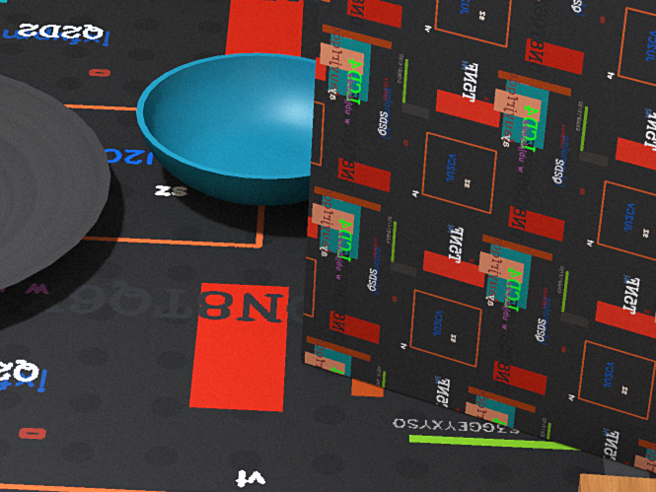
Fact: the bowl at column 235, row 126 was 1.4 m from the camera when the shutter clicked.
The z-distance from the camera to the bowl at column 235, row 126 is 1.4 m.
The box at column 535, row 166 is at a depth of 1.114 m.
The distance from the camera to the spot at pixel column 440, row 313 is 1.175 m.
